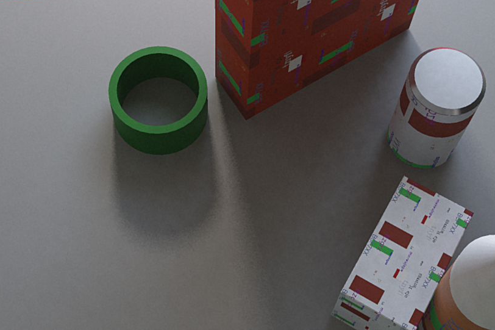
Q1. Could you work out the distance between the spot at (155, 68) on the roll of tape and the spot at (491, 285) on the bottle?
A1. 39.2 centimeters.

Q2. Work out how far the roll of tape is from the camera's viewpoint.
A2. 90 centimeters.

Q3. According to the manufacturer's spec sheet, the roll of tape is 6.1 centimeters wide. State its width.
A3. 6.1 centimeters.

